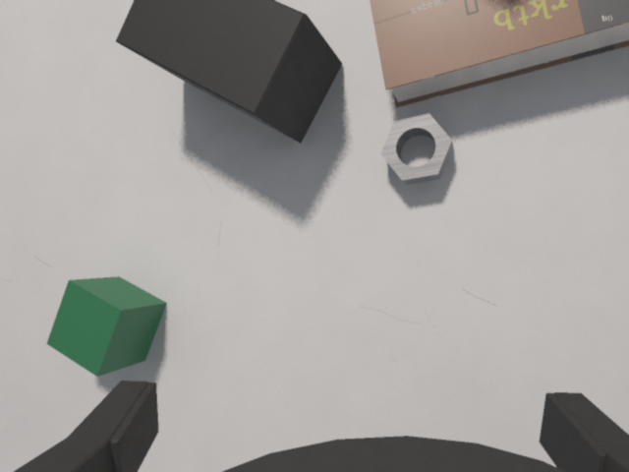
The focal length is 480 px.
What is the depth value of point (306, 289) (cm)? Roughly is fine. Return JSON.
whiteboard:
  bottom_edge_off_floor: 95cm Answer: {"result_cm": 23}
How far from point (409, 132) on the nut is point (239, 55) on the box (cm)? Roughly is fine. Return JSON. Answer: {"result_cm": 8}
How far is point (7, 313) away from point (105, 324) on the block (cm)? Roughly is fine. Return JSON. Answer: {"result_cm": 11}
